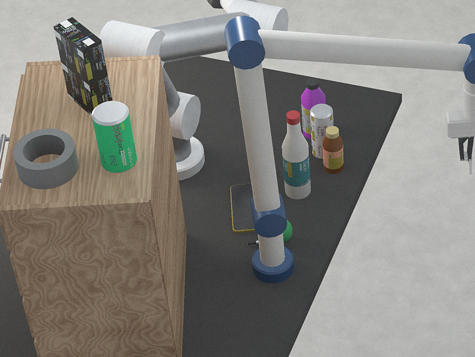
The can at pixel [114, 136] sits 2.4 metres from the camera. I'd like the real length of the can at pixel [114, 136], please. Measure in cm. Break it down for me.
Distance from the camera ≈ 240.0 cm (as stated)
Opposite edges: (107, 101), (122, 172)
Span in pixels = √((122 - 107)² + (172 - 101)²) = 73 px
Focal length ≈ 1350 px
Real span = distance from the camera · span in pixels / focal length = 240.0 · 73 / 1350 = 13.0 cm
